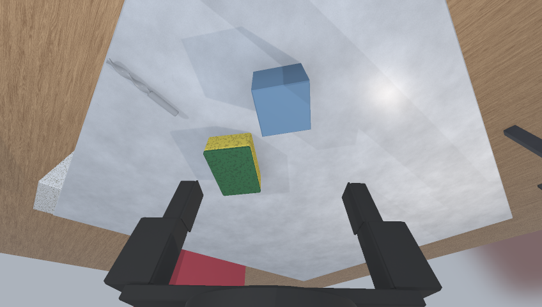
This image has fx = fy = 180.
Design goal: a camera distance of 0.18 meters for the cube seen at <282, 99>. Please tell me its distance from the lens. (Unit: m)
0.2 meters from the camera.

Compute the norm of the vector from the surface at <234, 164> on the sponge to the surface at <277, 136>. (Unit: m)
About 0.08 meters, straight-line.

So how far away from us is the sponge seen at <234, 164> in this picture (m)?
The depth is 0.29 meters.

